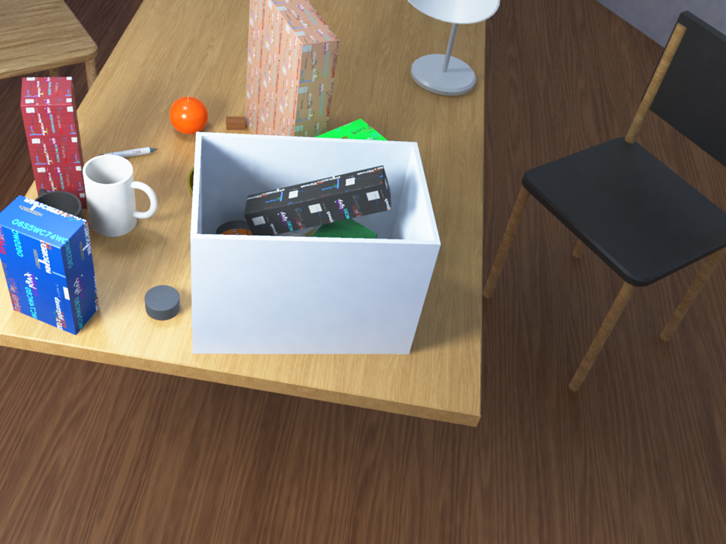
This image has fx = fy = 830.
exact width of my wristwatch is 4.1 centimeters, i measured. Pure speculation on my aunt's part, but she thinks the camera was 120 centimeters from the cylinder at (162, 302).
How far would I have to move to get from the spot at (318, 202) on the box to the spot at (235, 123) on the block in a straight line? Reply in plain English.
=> From the spot at (318, 202) on the box to the spot at (235, 123) on the block it is 44.8 centimeters.
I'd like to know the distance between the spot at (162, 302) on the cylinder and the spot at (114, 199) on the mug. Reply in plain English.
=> The direct distance between the spot at (162, 302) on the cylinder and the spot at (114, 199) on the mug works out to 17.6 centimeters.
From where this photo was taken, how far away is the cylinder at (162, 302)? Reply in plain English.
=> The distance between the lens and the cylinder at (162, 302) is 114.6 centimeters.
